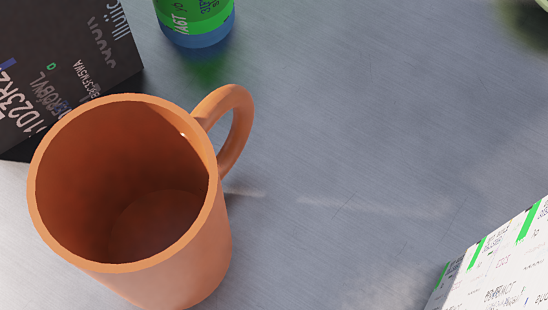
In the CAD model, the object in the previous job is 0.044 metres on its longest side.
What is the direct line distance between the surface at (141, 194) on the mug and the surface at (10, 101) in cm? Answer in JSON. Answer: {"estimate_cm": 7.9}
